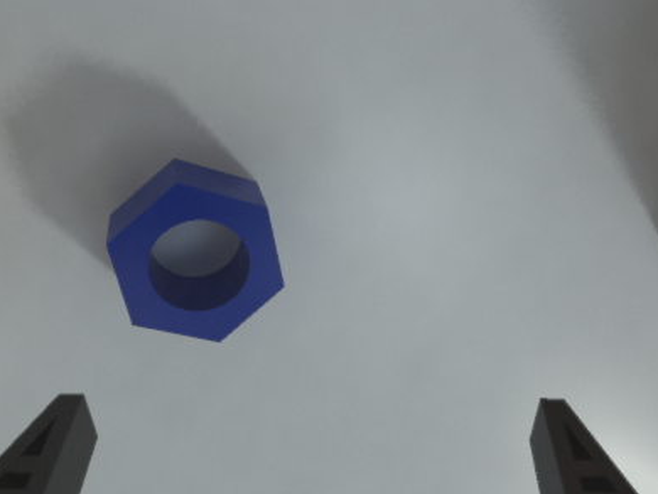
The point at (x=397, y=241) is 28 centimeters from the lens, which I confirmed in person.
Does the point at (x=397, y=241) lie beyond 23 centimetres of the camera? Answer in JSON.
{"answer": true}
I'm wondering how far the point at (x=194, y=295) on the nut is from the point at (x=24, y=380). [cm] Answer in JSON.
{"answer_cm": 7.1}
